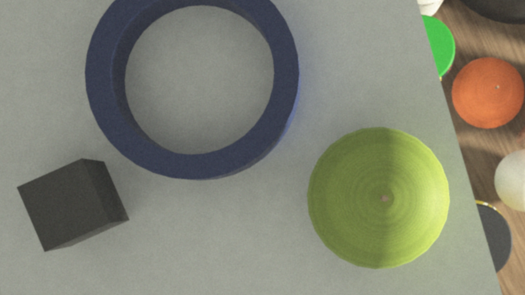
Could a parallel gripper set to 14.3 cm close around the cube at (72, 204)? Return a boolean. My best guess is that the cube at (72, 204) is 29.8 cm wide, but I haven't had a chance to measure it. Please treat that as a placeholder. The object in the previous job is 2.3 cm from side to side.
True
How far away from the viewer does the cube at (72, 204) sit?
Approx. 31.2 cm
